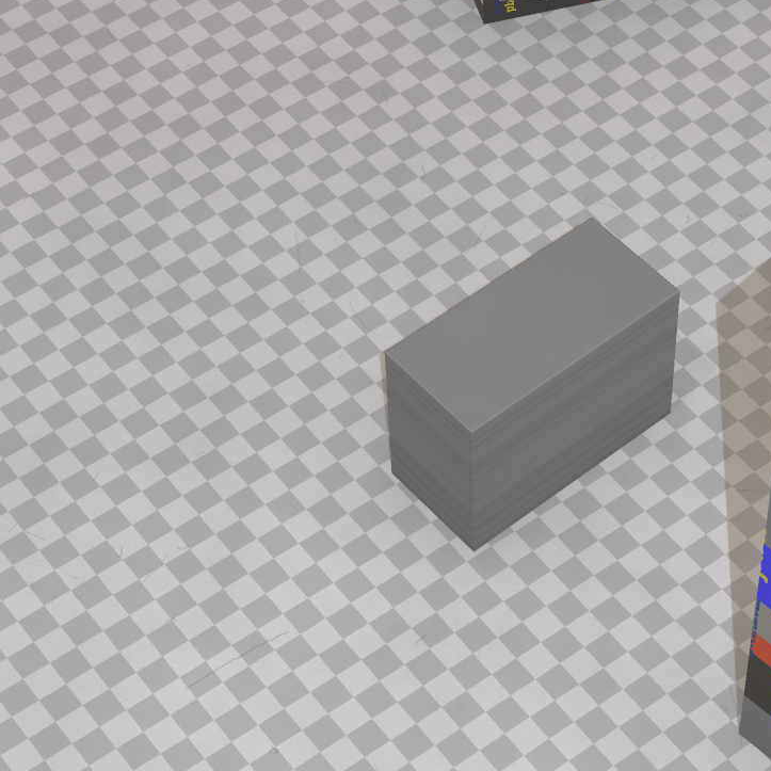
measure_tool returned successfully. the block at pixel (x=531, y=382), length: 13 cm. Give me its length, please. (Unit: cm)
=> Based on your figure, 13 cm.
